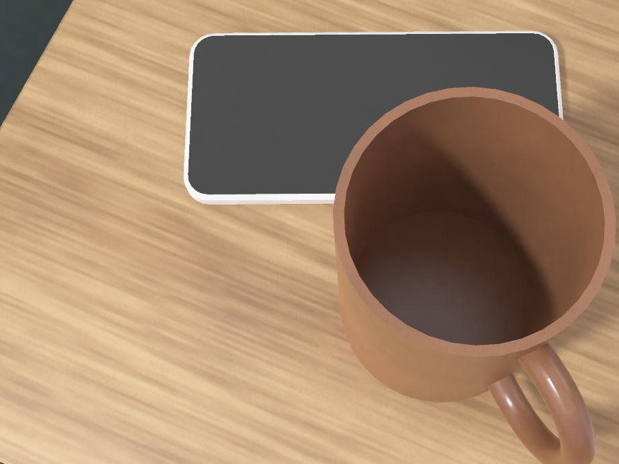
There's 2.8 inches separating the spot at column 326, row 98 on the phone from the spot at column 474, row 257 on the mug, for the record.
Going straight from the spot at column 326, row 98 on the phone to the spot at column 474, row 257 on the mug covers 2.8 inches.
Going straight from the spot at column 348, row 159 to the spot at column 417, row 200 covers 3 inches.
